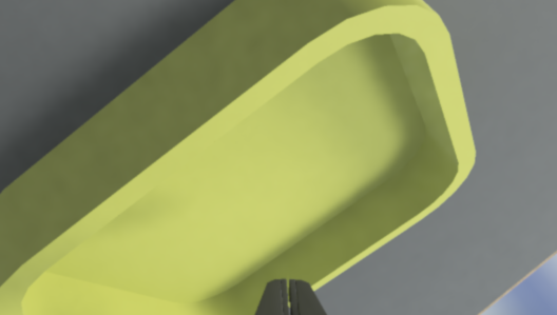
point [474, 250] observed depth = 0.338m.
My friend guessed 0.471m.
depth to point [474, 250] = 0.338m.
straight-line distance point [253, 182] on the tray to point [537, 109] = 0.13m.
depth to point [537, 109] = 0.211m.
